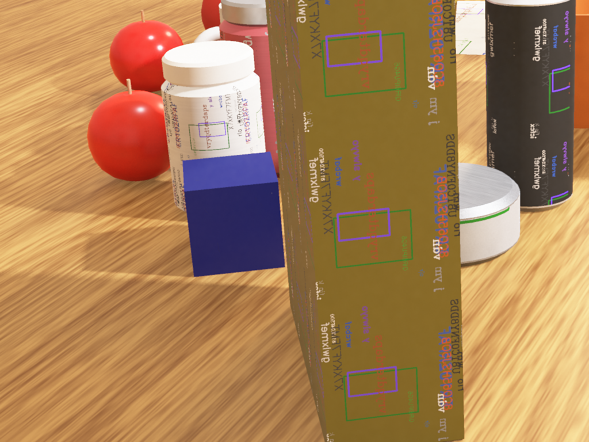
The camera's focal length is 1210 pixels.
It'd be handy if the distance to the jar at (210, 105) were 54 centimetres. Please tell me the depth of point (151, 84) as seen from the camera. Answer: 103.5 centimetres
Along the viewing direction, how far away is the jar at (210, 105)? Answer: 73.8 centimetres
